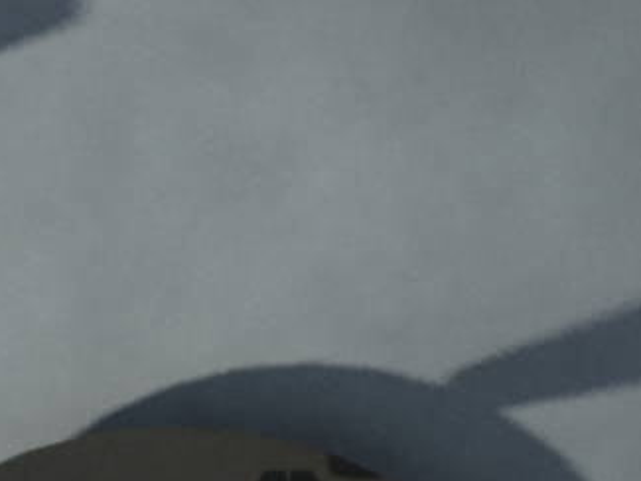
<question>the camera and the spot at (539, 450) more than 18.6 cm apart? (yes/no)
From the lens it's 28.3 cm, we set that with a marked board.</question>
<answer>Yes</answer>
